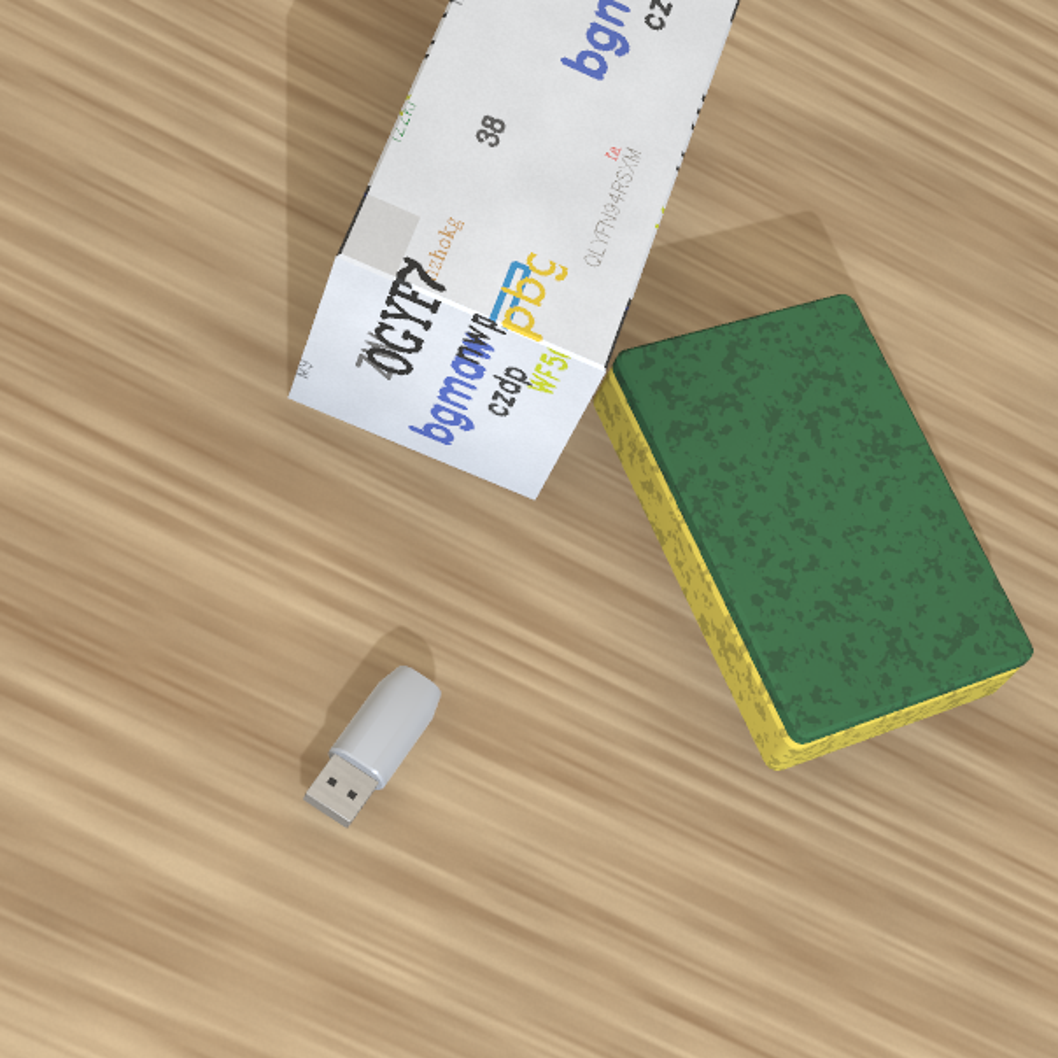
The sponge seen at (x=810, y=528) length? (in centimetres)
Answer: Around 11.1 centimeters, longest side.
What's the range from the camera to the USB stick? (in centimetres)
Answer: Around 57.1 centimeters.
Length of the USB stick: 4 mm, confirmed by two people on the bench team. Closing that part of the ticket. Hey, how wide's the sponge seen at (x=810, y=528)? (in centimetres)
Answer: I'd estimate 7.4 centimeters.
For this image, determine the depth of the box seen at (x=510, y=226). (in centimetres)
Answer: It's about 57.4 centimeters away.
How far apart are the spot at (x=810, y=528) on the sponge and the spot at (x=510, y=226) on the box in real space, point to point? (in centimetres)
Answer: Close to 10.5 centimeters.
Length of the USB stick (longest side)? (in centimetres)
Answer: Roughly 4 centimeters. The 4 mm figure must have the wrong number or unit.
